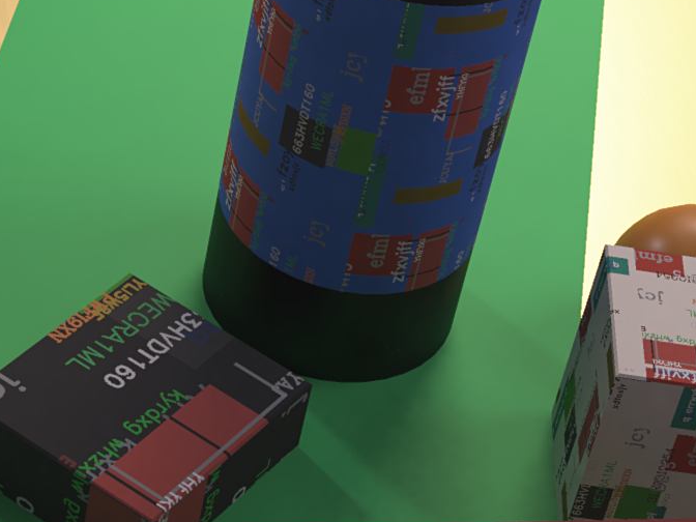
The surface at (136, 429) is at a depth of 79.3 cm.
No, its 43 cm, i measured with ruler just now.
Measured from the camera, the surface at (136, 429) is 43 cm away.
